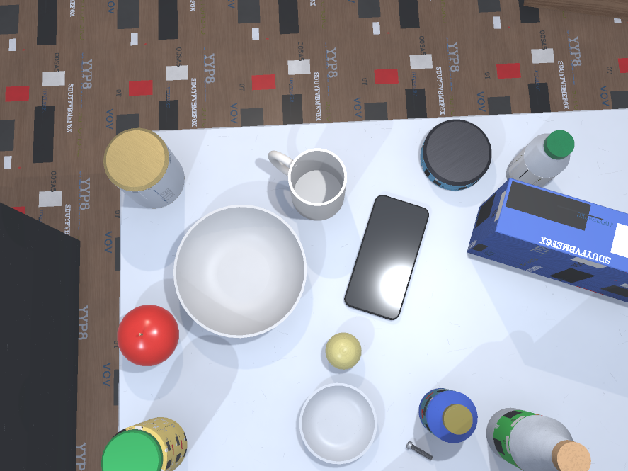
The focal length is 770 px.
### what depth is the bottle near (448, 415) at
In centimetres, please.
80.1 centimeters

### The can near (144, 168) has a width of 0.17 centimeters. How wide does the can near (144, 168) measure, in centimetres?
It looks closer to 7 centimeters, so I'd double-check that 0.17 centimeters.

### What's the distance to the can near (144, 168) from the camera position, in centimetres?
86.5 centimeters

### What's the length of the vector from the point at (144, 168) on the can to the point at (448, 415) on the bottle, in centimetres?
42.4 centimeters

